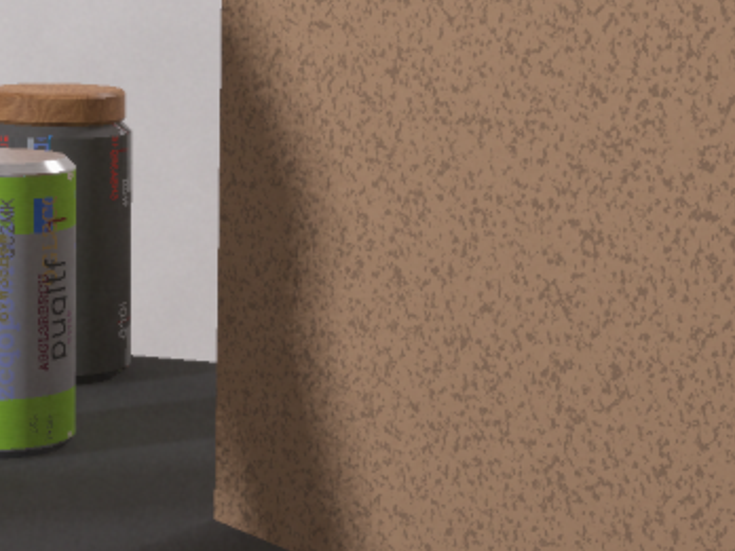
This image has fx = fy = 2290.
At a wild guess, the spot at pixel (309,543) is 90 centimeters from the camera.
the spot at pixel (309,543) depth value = 80.5 centimeters
